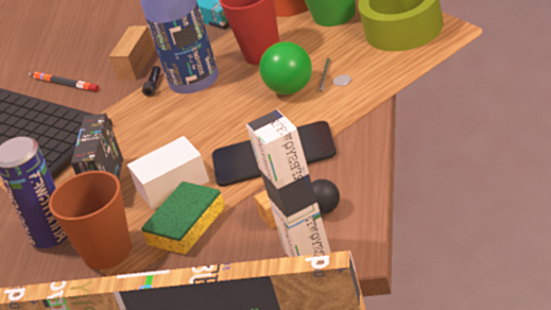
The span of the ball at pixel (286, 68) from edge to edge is 0.06 m.
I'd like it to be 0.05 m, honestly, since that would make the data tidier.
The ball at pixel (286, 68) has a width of 0.06 m.
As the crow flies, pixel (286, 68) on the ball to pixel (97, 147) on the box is 0.26 m.
